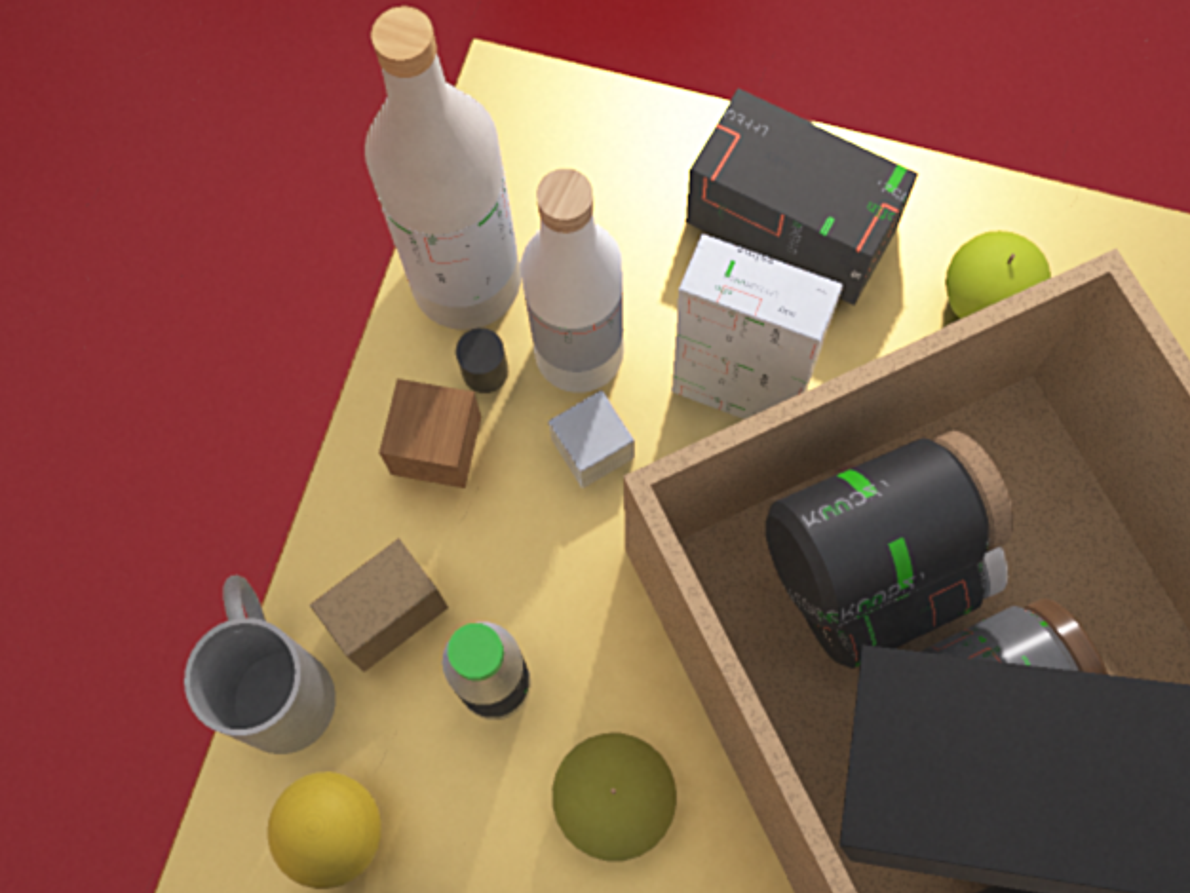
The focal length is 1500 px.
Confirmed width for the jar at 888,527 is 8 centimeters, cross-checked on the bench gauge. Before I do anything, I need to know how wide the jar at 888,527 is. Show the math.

Real size = 8.0 cm, as given
No estimate is needed, so the answer is 8.0 cm.
